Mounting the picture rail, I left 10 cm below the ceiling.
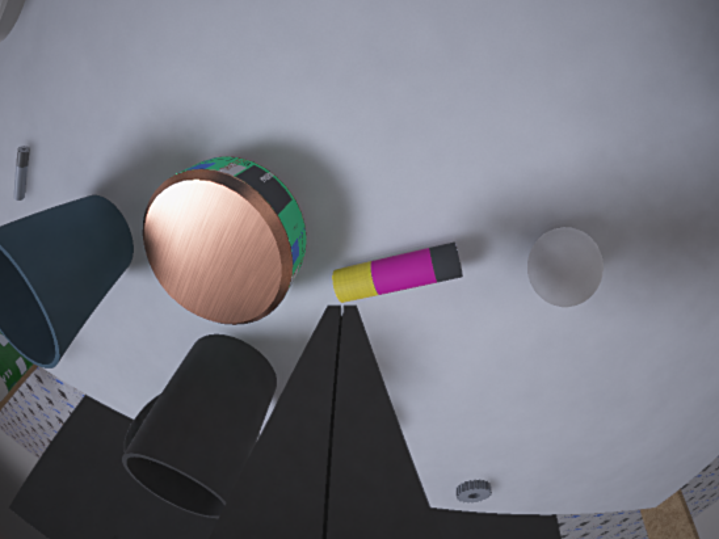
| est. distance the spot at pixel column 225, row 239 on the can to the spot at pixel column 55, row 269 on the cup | 9.2 cm |
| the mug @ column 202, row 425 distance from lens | 17.2 cm |
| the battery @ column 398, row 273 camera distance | 17.6 cm |
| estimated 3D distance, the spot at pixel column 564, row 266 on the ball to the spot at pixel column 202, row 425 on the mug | 19.8 cm |
